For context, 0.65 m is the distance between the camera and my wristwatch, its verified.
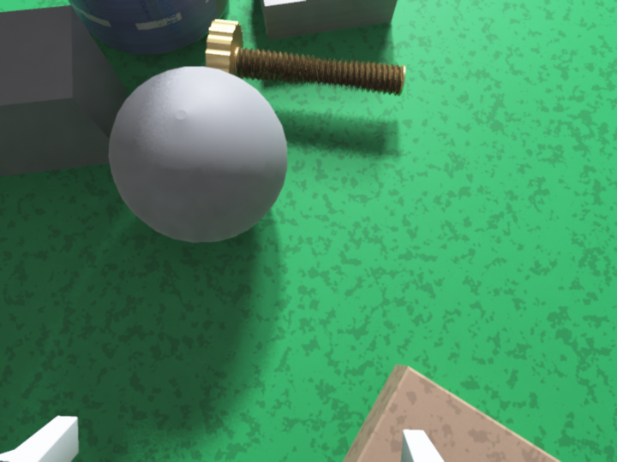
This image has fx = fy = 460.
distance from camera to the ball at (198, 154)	0.124 m
